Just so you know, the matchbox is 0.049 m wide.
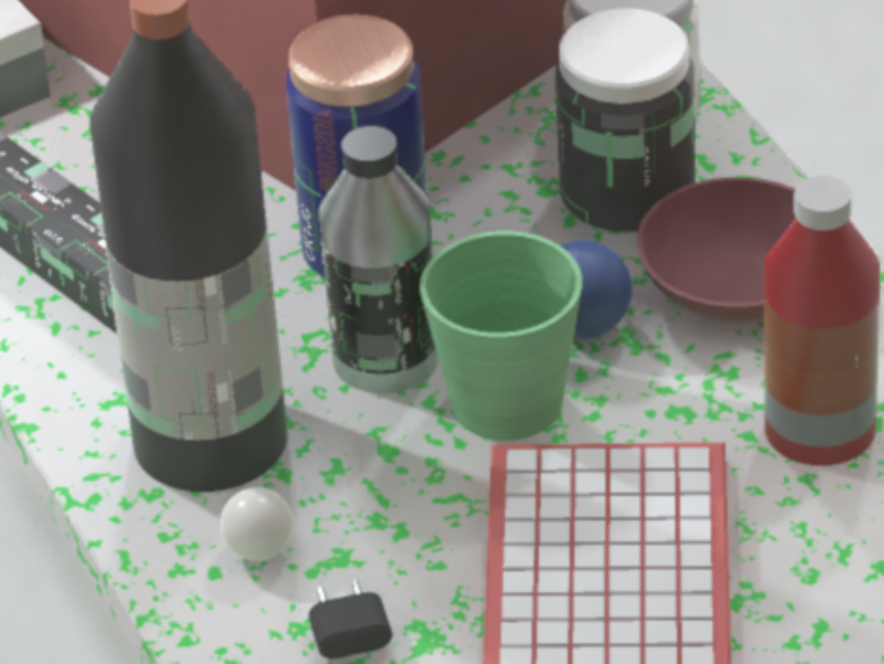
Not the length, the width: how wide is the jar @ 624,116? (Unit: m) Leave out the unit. 0.08
